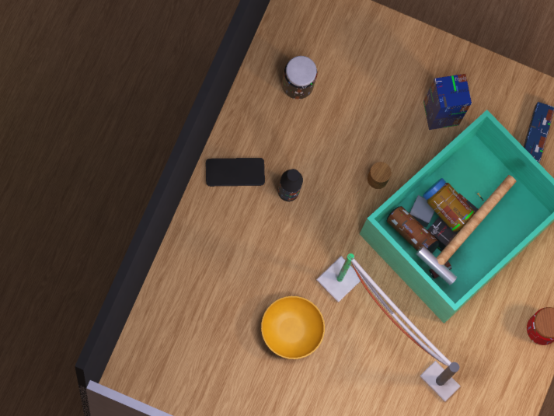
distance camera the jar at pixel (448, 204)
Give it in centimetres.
Approximately 473 cm
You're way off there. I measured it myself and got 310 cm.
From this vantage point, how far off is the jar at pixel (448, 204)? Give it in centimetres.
310 cm
